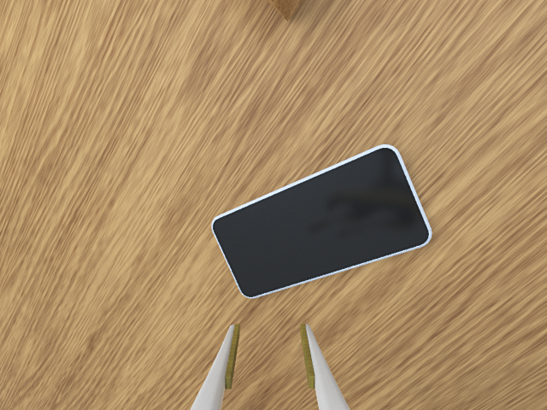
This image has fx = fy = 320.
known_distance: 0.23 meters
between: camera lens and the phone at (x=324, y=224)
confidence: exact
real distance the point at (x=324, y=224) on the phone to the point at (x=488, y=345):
0.138 meters.
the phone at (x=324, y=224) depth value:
0.23 meters.
